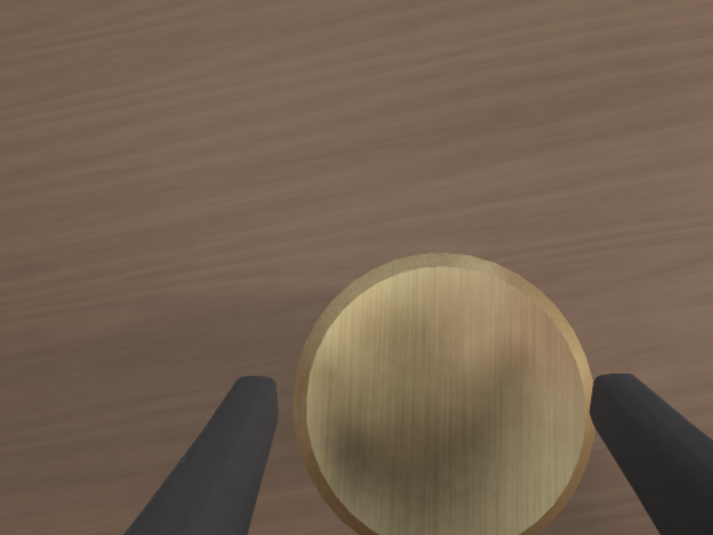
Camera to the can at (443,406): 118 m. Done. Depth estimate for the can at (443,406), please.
I think there's been a mix-up: it looks like 118 mm, not 118 m.
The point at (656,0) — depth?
240 mm
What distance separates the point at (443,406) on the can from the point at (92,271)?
195 mm
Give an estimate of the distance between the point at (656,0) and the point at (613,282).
144 mm
